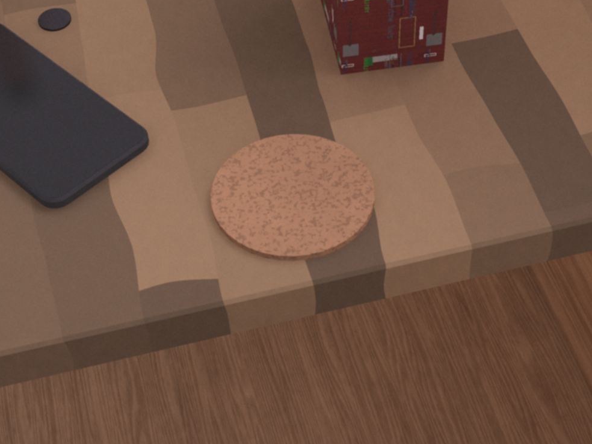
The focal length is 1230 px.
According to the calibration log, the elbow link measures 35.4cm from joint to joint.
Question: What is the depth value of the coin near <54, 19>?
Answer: Approximately 78.5cm.

